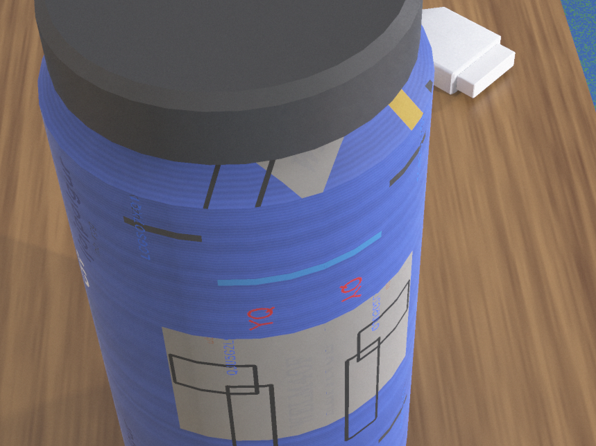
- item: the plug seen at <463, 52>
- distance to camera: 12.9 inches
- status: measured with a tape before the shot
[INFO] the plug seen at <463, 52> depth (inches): 12.9
